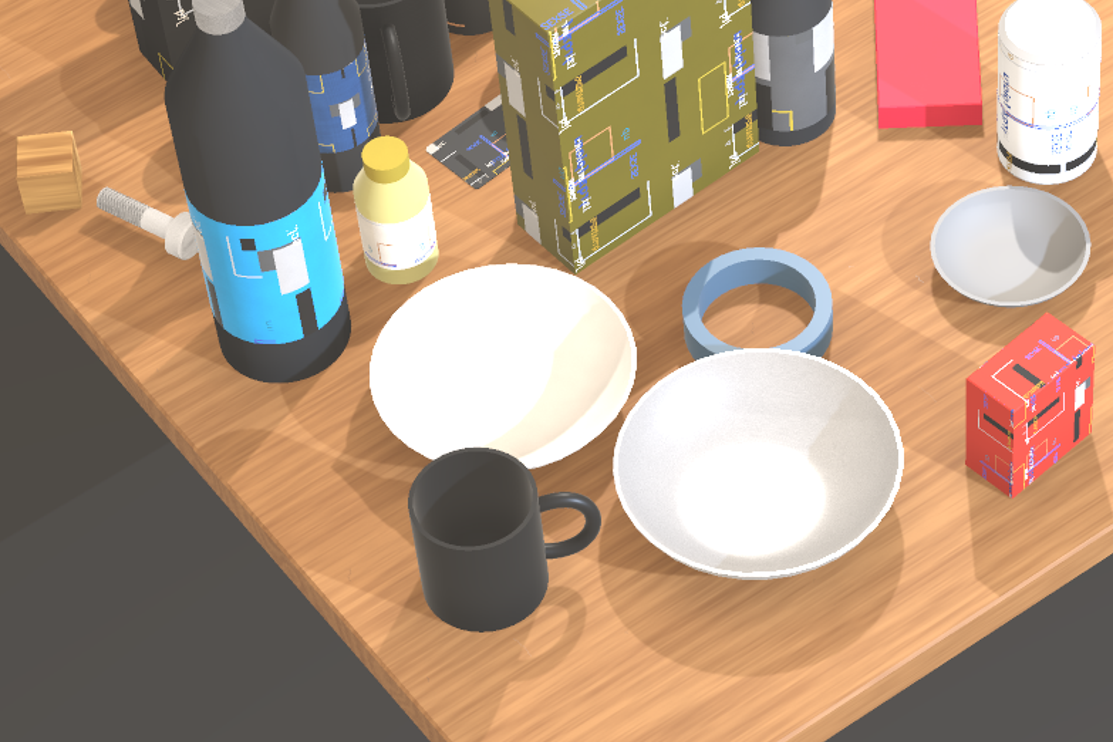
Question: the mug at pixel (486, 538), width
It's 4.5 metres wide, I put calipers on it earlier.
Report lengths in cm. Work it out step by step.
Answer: 4.5 metres can't be right, so I'll go by the picture.
Depth ≈ 244.5 cm
Opposite edges: (416, 476), (546, 585)
Size in pixels = √((546 - 416)² + (585 - 476)²) = 170 px
Focal length ≈ 3980 px
True size = depth × size in pixels / focal length = 244.5 × 170 / 3980 = 10.4 cm
